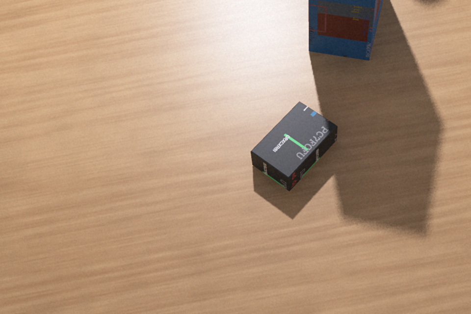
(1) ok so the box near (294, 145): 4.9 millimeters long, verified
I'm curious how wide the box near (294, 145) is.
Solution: about 51 millimeters
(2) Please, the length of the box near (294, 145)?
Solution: I think there's been a mix-up: it looks like 76 millimeters, not 4.9 millimeters.
